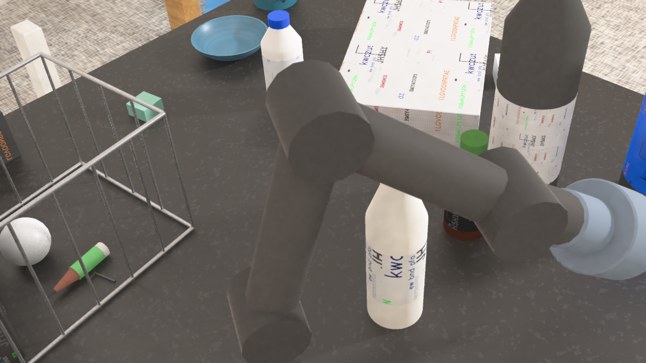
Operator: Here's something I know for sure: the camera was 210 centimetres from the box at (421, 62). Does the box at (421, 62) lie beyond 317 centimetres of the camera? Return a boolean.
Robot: false
